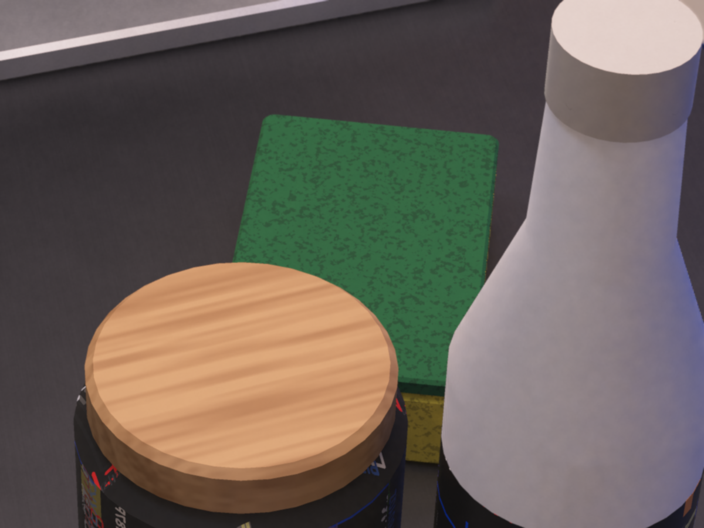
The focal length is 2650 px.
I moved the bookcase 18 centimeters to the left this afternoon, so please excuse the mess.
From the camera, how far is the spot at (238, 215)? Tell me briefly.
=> About 83.3 centimeters from the camera.
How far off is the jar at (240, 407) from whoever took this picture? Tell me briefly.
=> Close to 61.9 centimeters.
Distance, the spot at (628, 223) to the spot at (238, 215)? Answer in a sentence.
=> They're about 30.8 centimeters apart.
